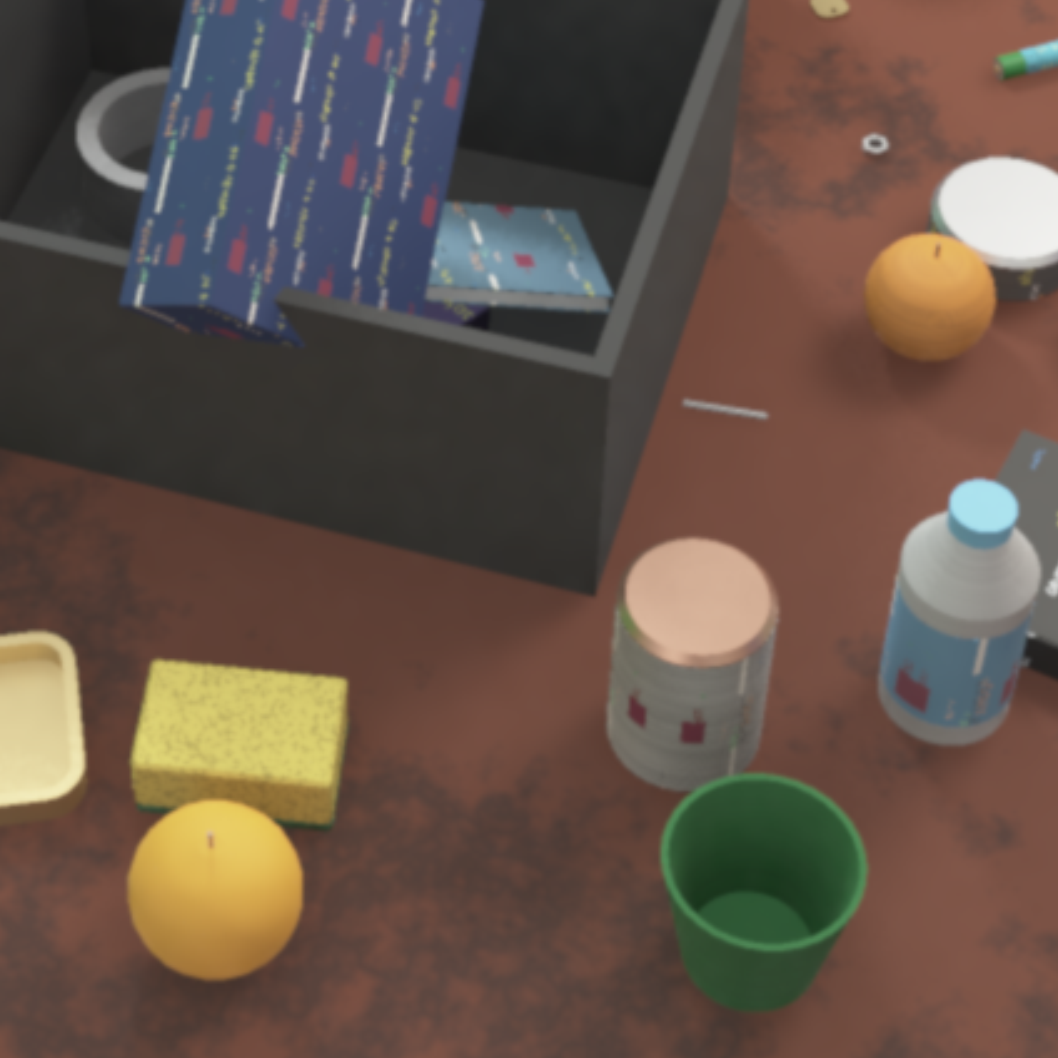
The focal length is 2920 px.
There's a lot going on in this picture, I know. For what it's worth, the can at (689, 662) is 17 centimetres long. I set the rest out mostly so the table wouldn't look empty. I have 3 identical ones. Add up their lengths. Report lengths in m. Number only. 0.51
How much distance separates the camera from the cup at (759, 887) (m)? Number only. 1.87
